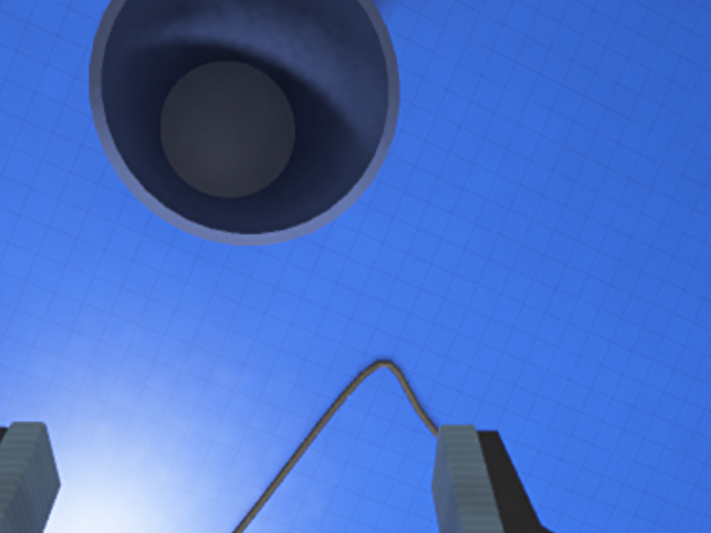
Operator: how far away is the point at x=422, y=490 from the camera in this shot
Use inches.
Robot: 11.7
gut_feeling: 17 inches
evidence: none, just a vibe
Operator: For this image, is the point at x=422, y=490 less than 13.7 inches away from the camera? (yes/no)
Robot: Yes.
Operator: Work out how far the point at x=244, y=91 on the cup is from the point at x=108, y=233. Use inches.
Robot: 2.8
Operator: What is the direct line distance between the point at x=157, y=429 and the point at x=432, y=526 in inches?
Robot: 4.6
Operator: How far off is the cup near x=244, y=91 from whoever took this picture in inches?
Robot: 10.5
